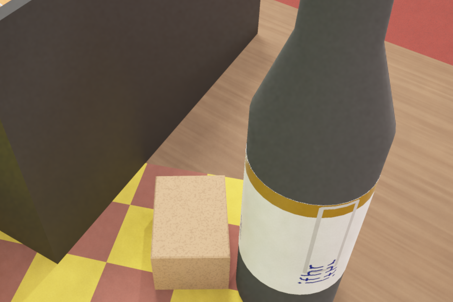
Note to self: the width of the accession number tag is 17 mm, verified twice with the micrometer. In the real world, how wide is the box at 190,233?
44 mm or so.
